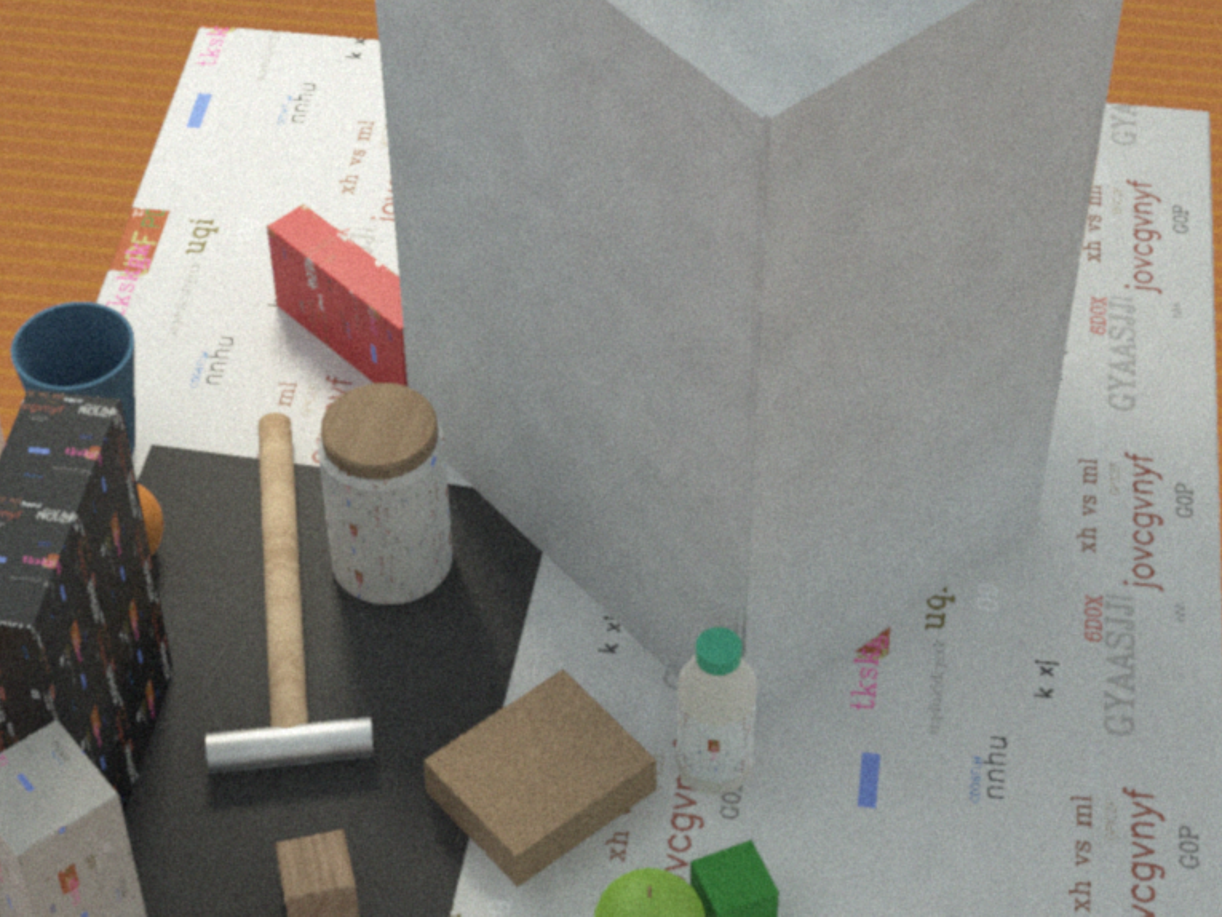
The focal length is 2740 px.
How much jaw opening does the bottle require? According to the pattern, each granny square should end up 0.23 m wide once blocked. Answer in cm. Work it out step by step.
Depth ≈ 178.9 cm
Edges: (678, 708), (755, 712)
Apparent size = √((755 - 678)² + (712 - 708)²) = 77 px
Physical size = depth × apparent size / focal length = 178.9 × 77 / 2740 = 5.0 cm
